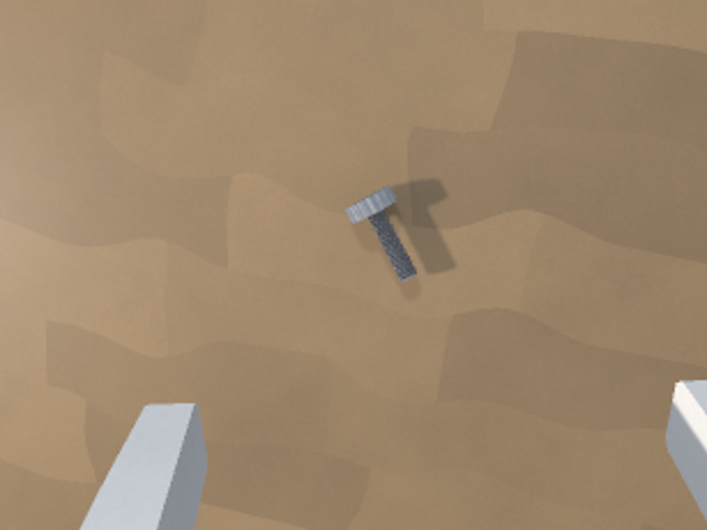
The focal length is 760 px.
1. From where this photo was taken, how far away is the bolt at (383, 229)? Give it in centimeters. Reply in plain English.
Approximately 17.9cm.
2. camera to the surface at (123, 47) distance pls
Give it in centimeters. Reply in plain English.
Approximately 18.8cm.
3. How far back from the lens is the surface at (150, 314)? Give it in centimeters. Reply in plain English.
That's 20cm.
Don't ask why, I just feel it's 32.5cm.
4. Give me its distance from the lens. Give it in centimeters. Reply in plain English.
I'd estimate 20cm.
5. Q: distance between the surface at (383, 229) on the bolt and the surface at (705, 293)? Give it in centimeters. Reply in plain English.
Roughly 7.8cm in a straight line.
